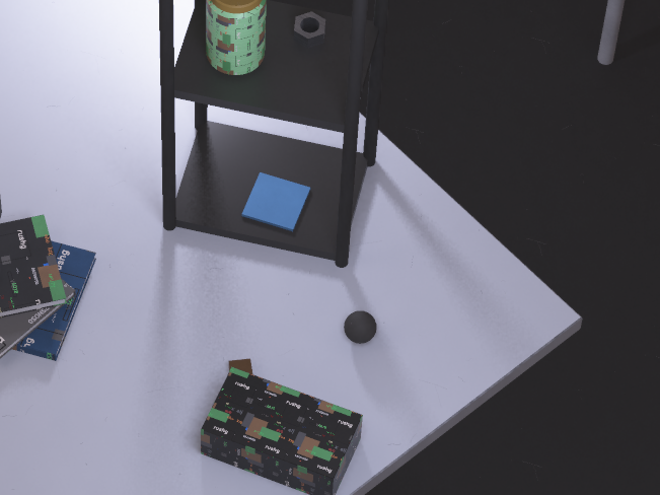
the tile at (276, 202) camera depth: 390 cm
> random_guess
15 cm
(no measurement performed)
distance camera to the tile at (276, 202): 390 cm
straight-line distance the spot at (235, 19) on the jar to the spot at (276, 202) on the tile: 41 cm
